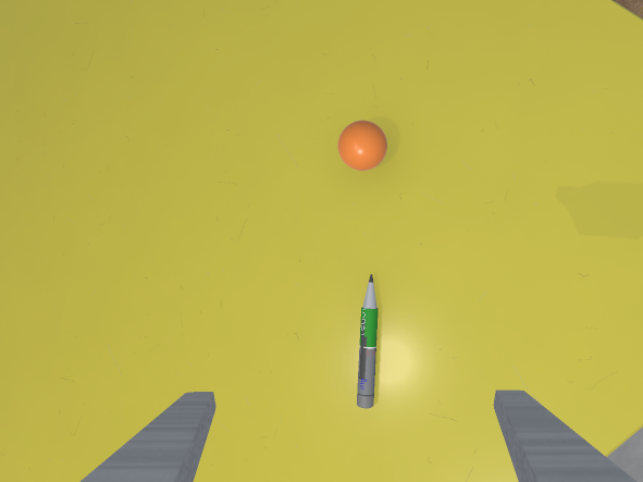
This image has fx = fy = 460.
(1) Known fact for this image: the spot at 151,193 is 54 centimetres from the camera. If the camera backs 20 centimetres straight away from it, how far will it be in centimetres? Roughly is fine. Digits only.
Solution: 74
